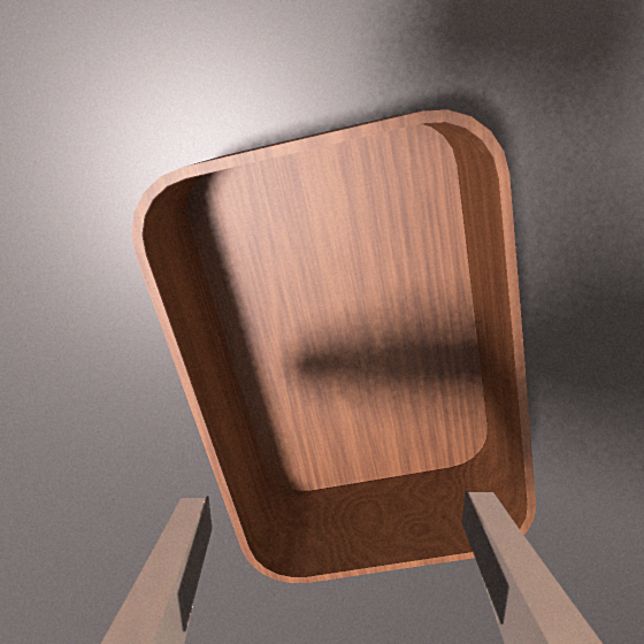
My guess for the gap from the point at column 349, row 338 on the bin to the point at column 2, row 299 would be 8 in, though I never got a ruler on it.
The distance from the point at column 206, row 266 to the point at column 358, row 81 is 4 in.
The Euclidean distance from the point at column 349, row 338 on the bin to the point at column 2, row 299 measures 6 in.
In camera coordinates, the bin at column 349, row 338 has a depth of 9 in.
